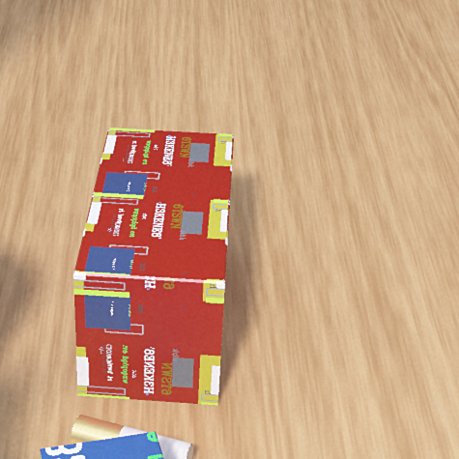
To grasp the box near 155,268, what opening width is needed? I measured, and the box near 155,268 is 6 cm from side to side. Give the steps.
Real size = 6.0 cm, as given
Answer: 6.0 cm
